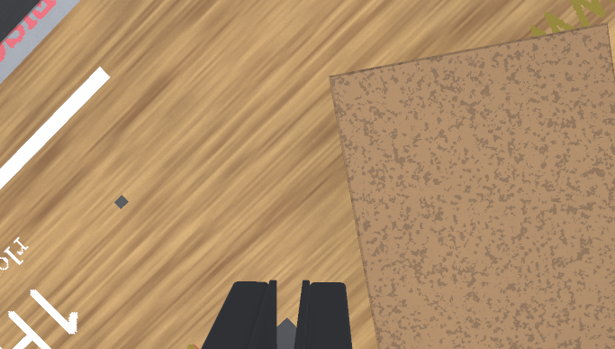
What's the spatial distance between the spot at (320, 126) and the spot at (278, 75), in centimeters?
2.9 cm
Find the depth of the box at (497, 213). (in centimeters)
15.6 cm
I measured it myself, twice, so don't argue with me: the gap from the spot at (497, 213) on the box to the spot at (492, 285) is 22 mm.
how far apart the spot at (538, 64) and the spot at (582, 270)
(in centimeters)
6.3 cm
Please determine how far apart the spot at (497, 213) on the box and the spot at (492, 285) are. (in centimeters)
2.2 cm
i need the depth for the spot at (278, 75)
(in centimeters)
20.8 cm
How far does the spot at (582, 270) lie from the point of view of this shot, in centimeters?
14.7 cm
